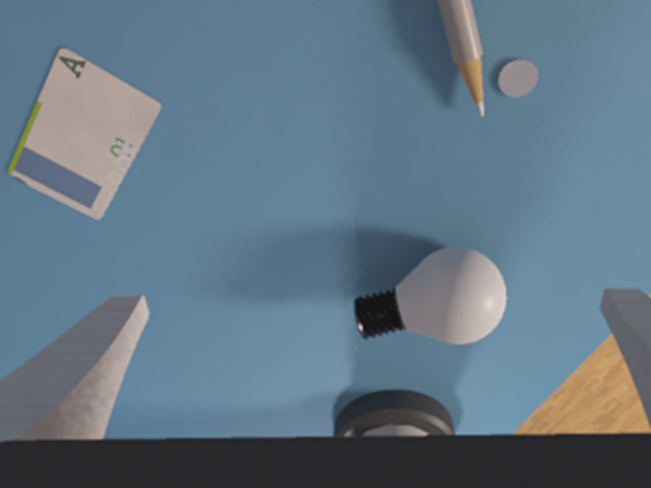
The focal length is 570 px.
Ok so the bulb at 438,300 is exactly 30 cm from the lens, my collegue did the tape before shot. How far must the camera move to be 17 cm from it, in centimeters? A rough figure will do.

13 cm

